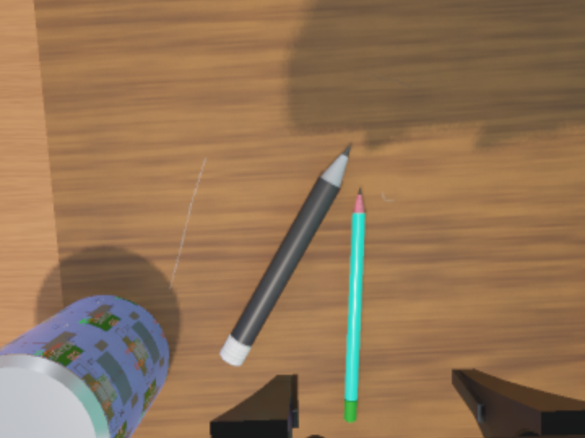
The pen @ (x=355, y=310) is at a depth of 32.9 cm.
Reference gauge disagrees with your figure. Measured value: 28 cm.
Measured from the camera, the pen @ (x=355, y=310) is 28 cm away.
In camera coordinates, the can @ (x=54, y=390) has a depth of 19.6 cm.
